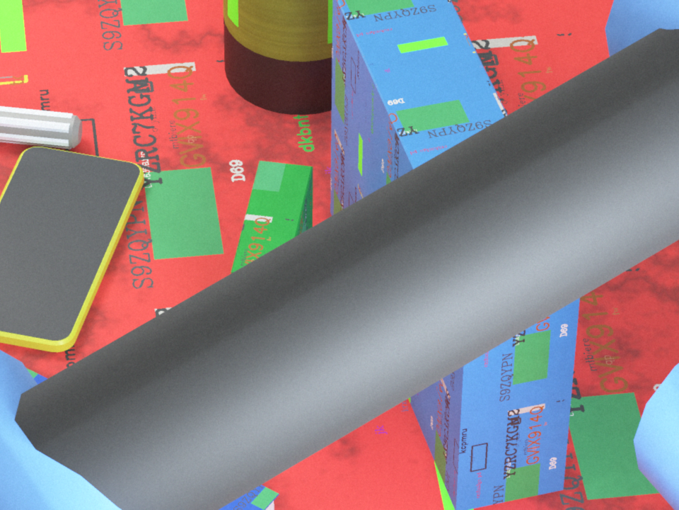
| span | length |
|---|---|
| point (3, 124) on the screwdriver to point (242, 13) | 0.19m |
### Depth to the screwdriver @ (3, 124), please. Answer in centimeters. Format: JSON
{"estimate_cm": 230.2}

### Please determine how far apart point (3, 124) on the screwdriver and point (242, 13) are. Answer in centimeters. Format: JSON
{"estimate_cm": 19}

